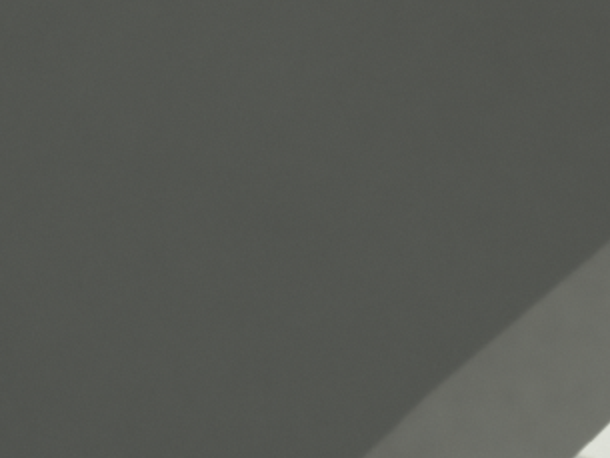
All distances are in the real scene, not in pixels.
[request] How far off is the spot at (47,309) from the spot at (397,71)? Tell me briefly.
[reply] Estimated: 37mm.
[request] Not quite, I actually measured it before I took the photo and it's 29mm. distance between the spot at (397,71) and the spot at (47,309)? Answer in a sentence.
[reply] No need to estimate: it's 29mm.
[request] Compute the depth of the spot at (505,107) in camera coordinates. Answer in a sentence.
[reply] The camera is 298mm from the spot at (505,107).
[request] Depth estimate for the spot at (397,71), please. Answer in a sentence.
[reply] That's 299mm.
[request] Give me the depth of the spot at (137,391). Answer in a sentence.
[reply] The depth is 299mm.
